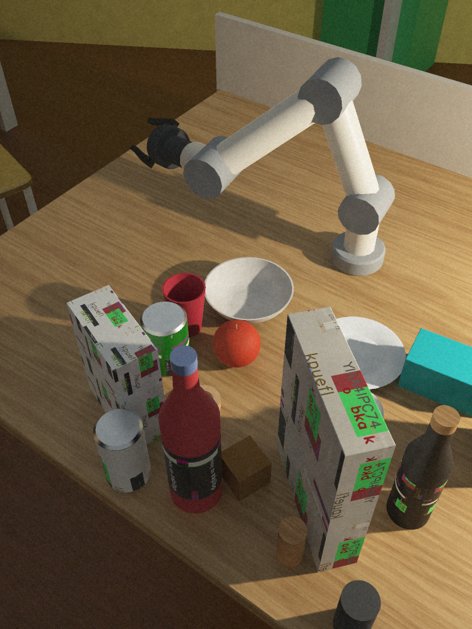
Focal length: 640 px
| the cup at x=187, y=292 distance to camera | 112 cm |
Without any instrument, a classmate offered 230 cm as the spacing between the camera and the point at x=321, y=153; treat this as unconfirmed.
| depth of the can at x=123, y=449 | 83.7 cm |
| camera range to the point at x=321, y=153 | 151.9 cm |
